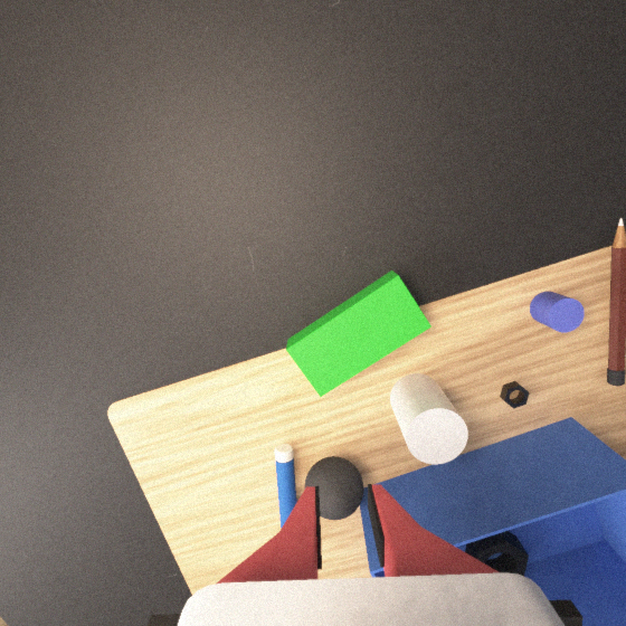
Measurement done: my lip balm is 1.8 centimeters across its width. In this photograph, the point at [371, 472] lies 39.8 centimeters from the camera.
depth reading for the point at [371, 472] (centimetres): 39.8
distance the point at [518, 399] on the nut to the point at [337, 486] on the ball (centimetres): 17.4
